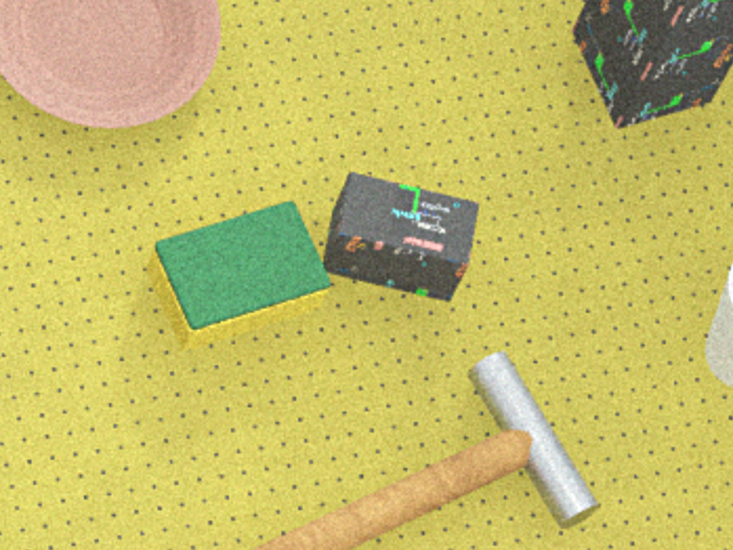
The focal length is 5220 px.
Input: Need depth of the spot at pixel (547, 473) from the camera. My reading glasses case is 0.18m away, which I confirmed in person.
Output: around 3.09m
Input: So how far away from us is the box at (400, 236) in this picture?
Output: around 3.11m
